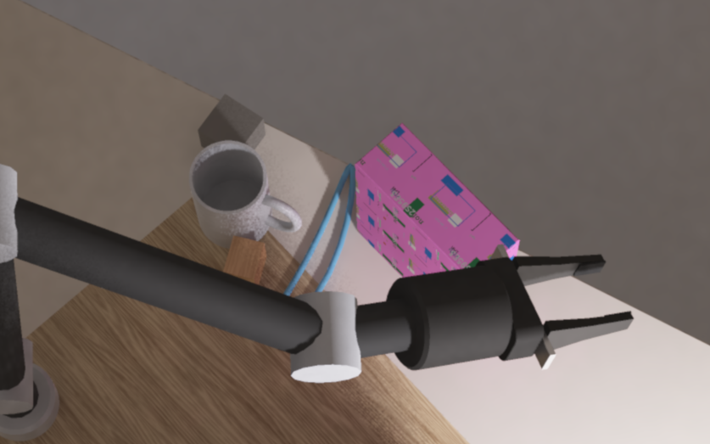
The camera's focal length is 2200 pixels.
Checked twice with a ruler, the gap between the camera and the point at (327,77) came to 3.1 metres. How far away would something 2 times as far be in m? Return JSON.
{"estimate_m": 6.2}
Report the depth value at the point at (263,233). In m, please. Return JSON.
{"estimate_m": 2.1}
